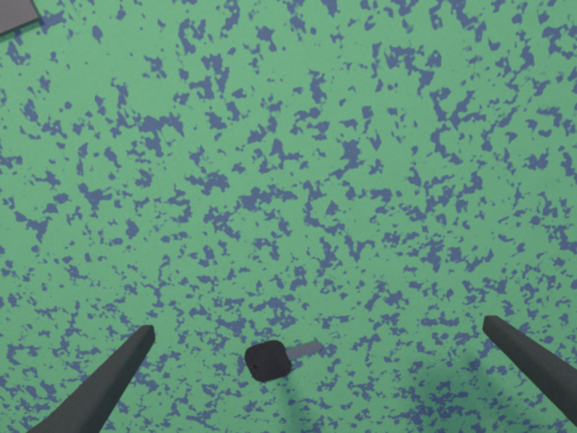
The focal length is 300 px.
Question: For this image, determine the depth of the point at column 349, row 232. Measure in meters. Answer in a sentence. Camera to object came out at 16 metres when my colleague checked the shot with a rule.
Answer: It looks closer to 0.175 metres, so I'd double-check that 16 metres.

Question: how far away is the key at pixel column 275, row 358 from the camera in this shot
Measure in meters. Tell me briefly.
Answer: Looks like 0.196 metres.

